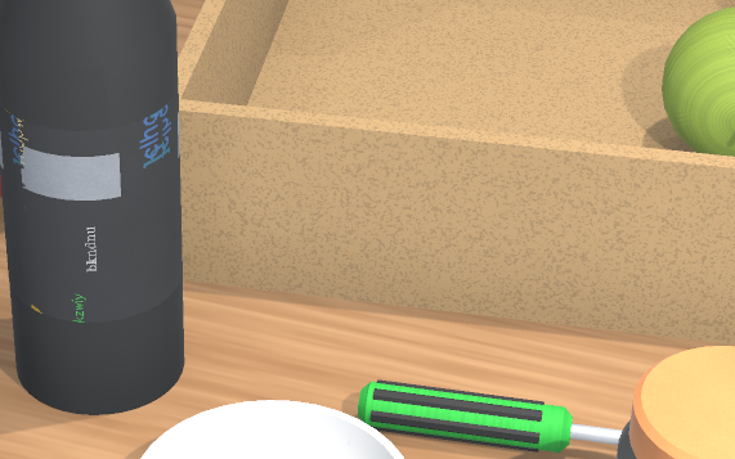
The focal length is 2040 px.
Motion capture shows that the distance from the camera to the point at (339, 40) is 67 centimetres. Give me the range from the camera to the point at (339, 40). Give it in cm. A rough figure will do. 67 centimetres
